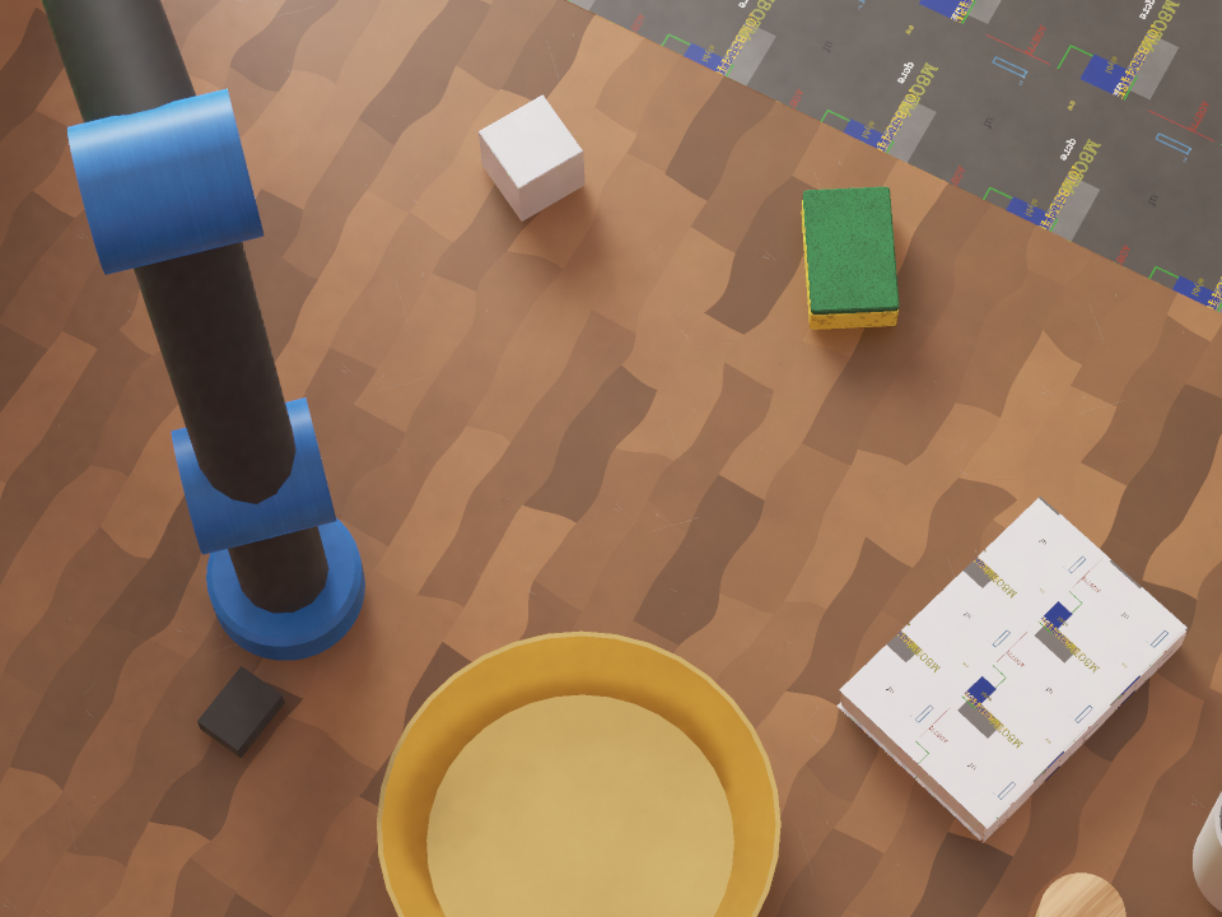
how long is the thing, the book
Approx. 0.18 metres
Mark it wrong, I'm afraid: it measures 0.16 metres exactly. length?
0.16 metres
